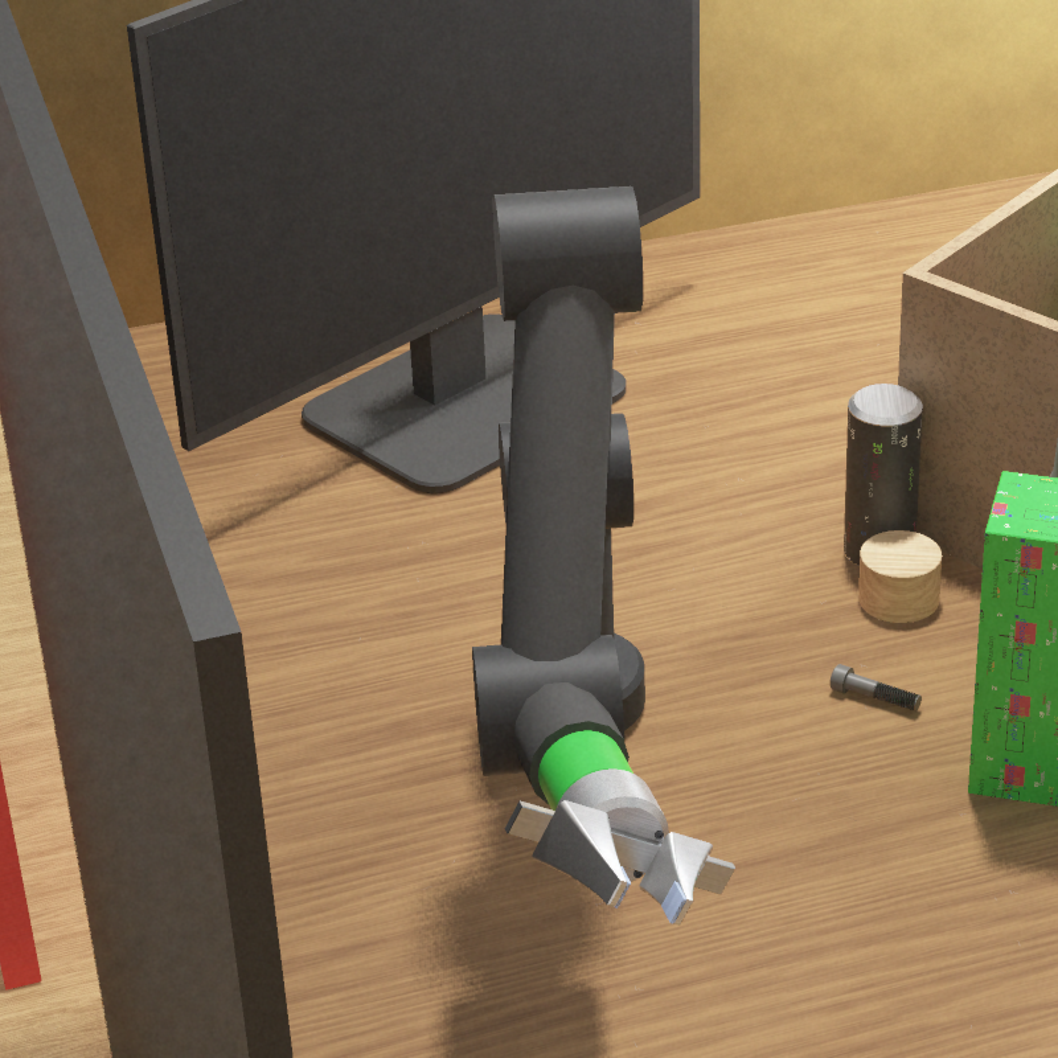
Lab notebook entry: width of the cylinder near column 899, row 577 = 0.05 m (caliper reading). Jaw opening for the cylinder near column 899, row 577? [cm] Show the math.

Physical size ≈ 5.0 cm, as given
No estimate is needed, so the answer is 5.0 cm.
